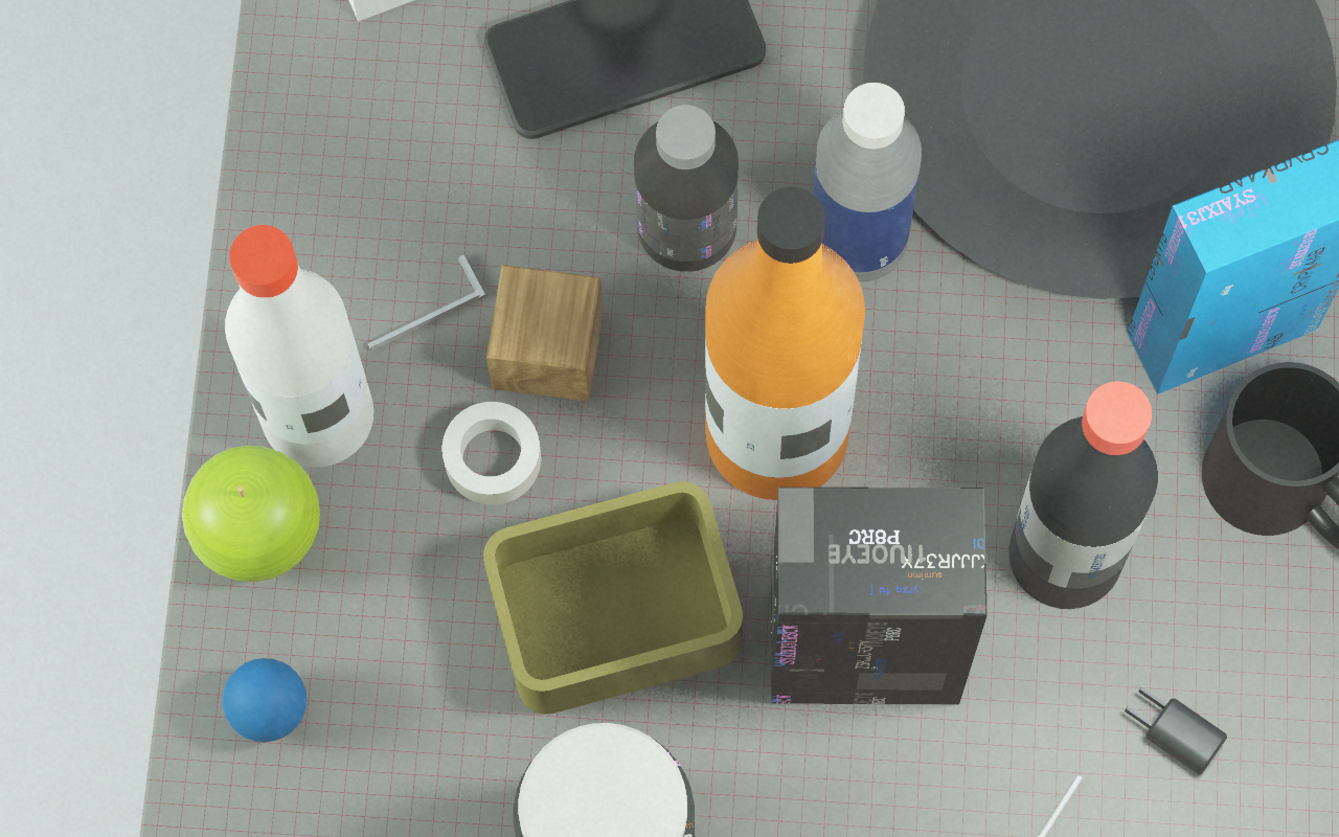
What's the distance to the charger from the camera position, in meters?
1.65 m

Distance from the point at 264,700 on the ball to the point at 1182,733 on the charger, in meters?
0.46 m

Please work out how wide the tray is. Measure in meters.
0.12 m

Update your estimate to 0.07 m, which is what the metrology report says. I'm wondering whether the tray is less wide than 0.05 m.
no

